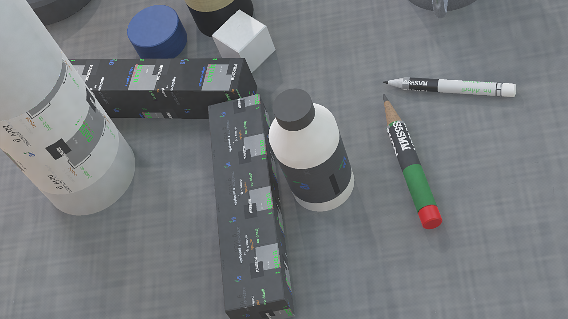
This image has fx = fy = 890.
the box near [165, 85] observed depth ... 79.8cm.
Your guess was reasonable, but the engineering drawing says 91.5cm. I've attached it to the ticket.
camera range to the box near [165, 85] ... 91.5cm.
